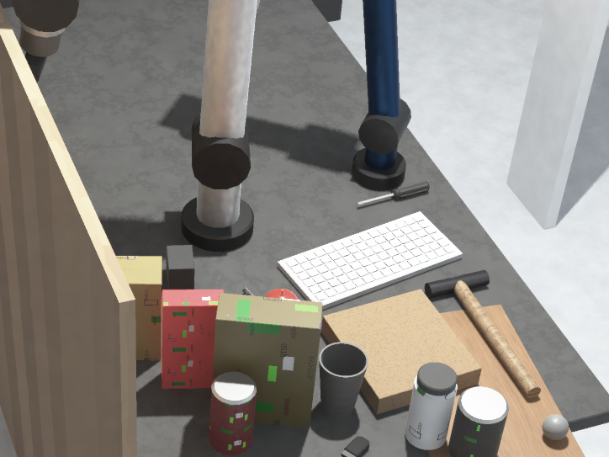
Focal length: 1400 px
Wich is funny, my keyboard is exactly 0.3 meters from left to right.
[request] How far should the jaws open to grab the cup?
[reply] The span of the cup from edge to edge is 0.06 meters.
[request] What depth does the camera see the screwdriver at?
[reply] The distance between the lens and the screwdriver is 2.55 meters.
